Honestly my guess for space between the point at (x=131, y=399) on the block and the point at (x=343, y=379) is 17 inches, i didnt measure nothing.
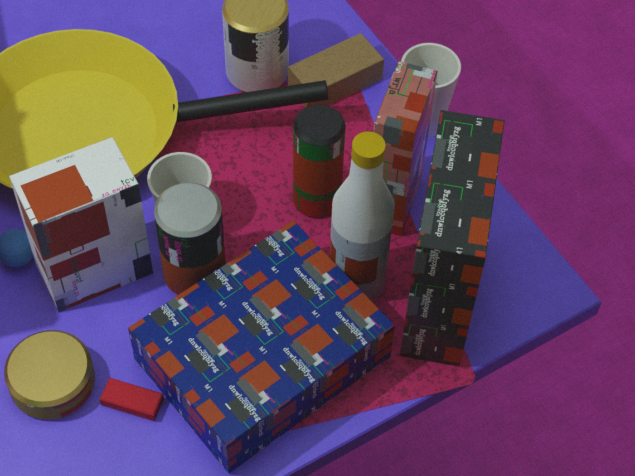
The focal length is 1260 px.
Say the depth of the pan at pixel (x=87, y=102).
It's about 57 inches away.

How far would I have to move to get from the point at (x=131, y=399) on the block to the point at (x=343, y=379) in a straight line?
They're about 8.2 inches apart.

